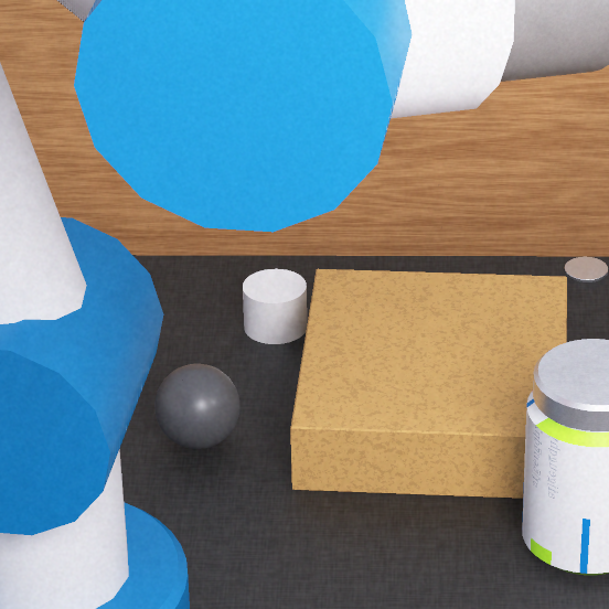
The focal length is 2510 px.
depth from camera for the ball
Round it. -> 123cm
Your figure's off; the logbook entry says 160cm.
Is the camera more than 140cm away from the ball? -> Yes
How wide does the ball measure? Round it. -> 5cm
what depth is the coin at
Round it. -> 180cm
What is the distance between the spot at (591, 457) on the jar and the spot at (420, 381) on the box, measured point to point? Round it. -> 18cm
